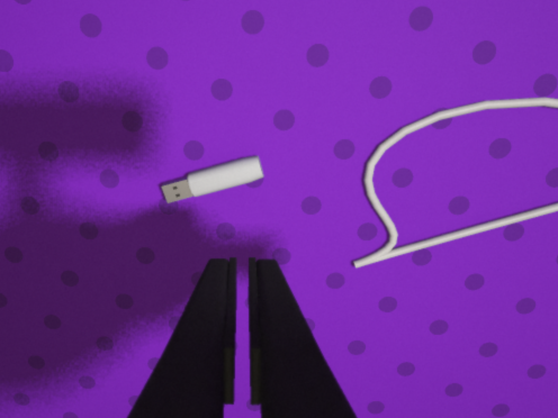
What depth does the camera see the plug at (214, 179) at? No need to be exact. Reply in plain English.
The camera sees the plug at (214, 179) at a depth of 0.17 meters.
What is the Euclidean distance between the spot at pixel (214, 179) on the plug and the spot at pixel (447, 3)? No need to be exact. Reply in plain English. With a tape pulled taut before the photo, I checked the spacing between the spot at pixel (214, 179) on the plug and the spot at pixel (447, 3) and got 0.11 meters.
The spot at pixel (214, 179) on the plug and the spot at pixel (447, 3) are 0.11 meters apart.
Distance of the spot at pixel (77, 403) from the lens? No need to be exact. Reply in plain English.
The spot at pixel (77, 403) has a depth from the camera of 0.23 meters.
